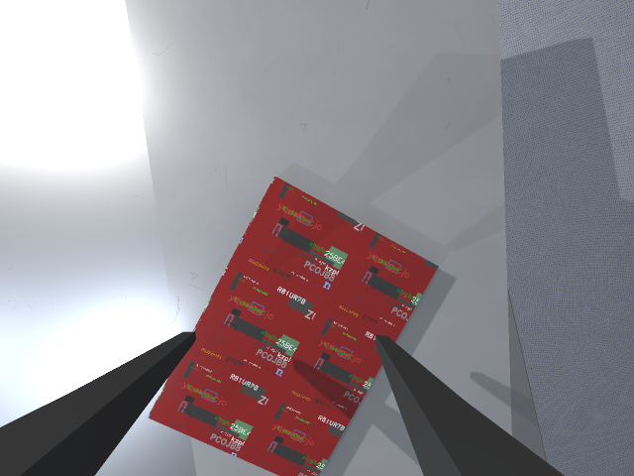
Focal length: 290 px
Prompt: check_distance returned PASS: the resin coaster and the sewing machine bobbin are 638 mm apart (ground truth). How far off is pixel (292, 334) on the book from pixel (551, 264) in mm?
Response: The distance from pixel (292, 334) on the book to pixel (551, 264) is 1400 mm.

